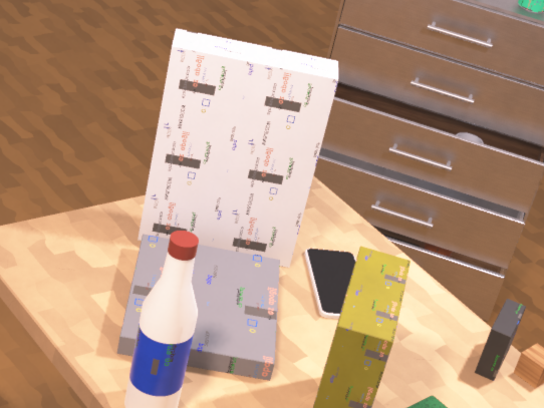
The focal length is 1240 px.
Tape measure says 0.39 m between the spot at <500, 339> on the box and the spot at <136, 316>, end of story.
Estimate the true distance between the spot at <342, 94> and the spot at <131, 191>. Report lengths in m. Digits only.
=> 0.52
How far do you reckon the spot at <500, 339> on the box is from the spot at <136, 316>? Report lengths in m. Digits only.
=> 0.39
